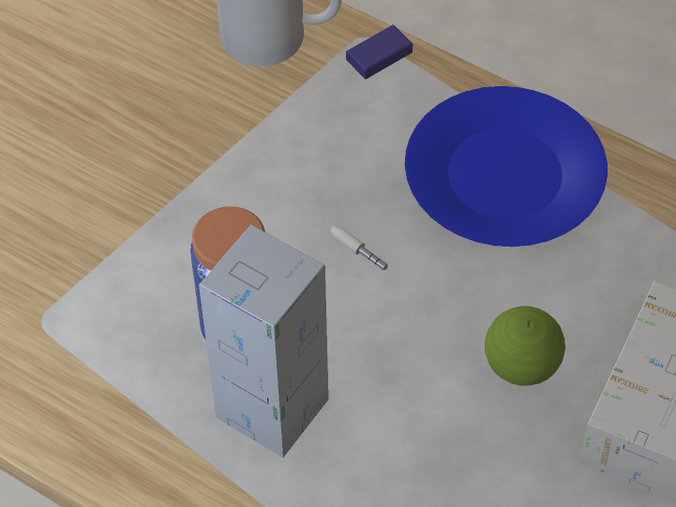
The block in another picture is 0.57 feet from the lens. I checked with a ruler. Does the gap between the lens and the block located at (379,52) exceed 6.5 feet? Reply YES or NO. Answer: NO
